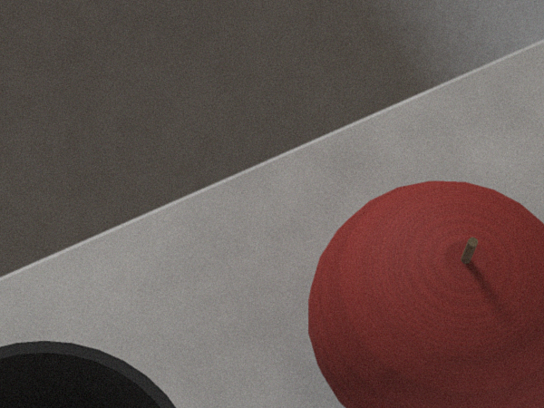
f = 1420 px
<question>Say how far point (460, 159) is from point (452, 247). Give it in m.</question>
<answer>0.099</answer>
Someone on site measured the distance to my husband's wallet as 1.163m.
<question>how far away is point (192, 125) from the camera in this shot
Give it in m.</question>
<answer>1.282</answer>
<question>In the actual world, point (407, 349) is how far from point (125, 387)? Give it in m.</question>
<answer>0.075</answer>
